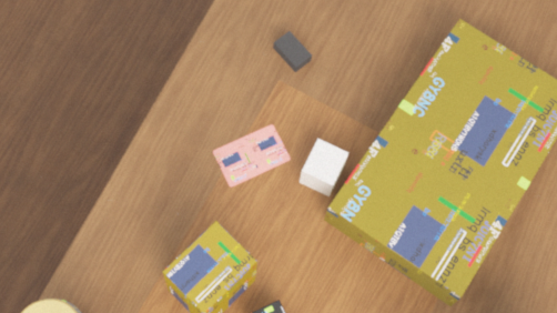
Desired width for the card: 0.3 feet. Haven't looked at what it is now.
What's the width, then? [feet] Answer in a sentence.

I'd estimate 0.2 feet.

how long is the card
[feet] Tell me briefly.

Estimated 0.3 feet.

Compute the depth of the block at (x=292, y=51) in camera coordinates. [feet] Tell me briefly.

4.3 feet or so.

